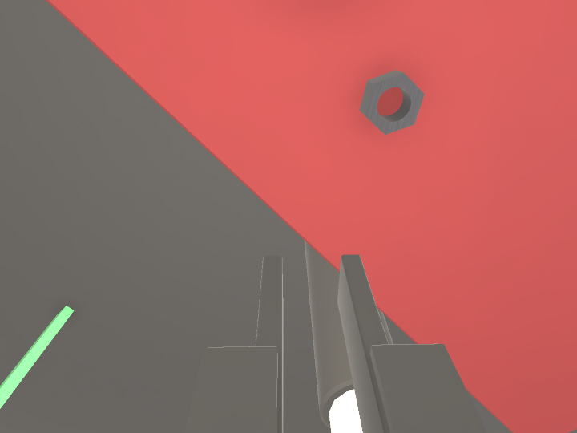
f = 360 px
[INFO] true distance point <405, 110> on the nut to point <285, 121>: 7.6 centimeters
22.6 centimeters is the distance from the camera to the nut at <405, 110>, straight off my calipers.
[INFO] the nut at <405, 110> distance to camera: 22.6 centimeters
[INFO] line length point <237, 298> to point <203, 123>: 110.5 centimeters
